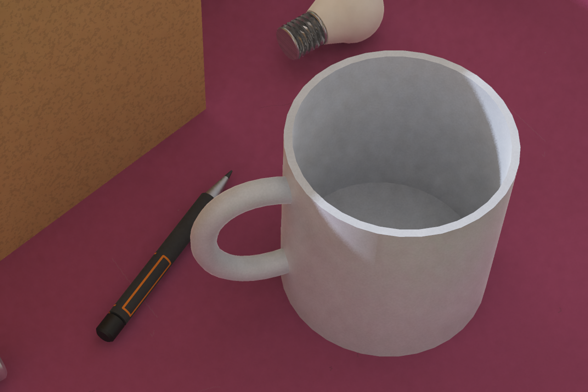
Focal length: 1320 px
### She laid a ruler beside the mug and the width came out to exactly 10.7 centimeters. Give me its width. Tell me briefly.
10.7 centimeters

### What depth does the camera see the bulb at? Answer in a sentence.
The camera is 67.9 centimeters from the bulb.

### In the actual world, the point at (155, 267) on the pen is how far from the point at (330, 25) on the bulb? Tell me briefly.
Straight line: 16.1 centimeters.

